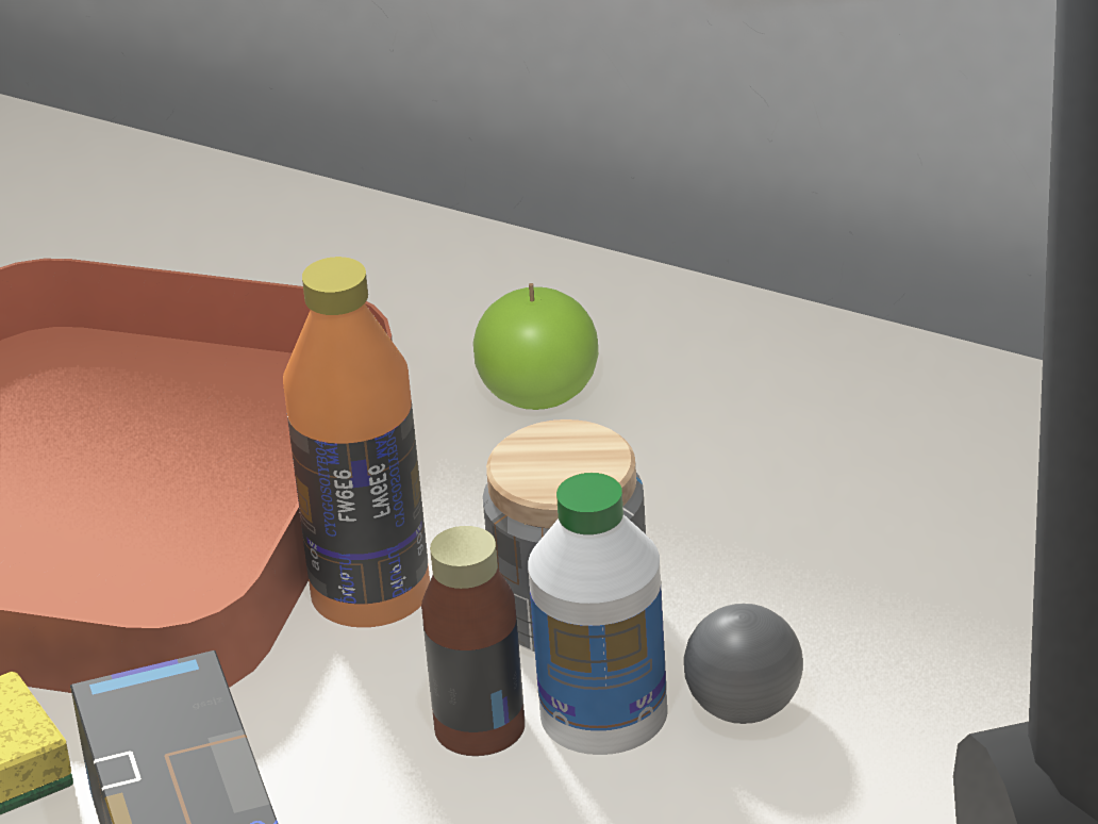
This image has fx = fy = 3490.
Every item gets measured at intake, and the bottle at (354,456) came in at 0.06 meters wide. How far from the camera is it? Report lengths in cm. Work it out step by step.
Real size = 6.0 cm (from the question)
Edges: (292, 449), (414, 434)
Size in pixels = sqrt((414 - 292)**2 + (449 - 434)**2) = 123 px
Depth = focal length * real size / size in pixels = 3490 * 6.0 / 123 = 170.2 cm
